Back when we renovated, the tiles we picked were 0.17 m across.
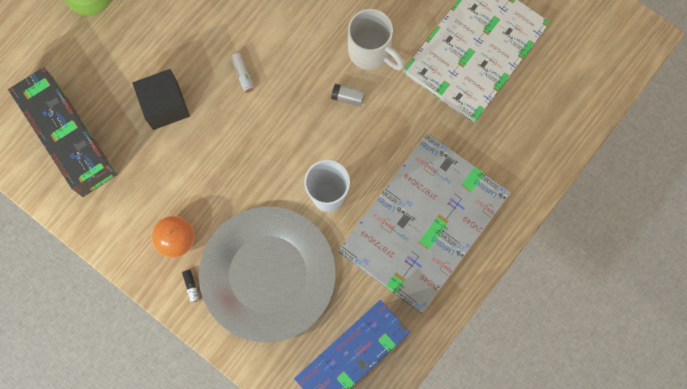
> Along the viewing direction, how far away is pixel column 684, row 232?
around 2.29 m
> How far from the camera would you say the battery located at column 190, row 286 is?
around 1.47 m
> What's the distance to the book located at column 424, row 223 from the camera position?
around 1.48 m
